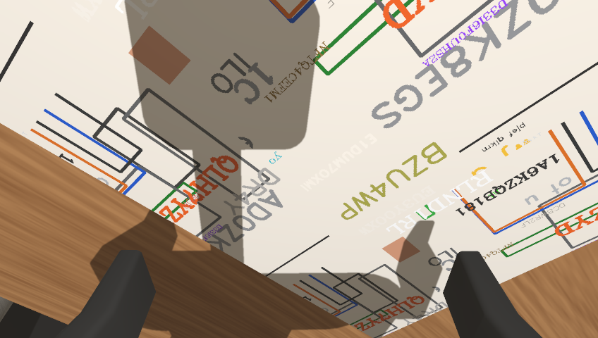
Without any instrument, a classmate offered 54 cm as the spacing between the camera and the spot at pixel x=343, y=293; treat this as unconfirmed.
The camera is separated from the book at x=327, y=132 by 11.7 cm.
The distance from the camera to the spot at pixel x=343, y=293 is 17.3 cm.
